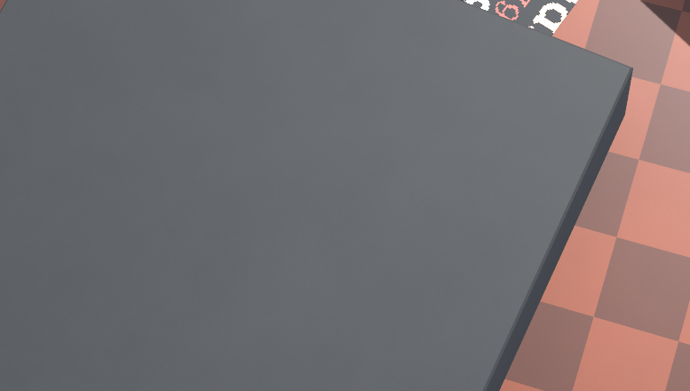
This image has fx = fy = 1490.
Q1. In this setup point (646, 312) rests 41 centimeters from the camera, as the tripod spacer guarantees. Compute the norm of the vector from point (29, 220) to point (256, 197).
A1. ~6.1 centimeters

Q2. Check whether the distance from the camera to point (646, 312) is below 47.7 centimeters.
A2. yes

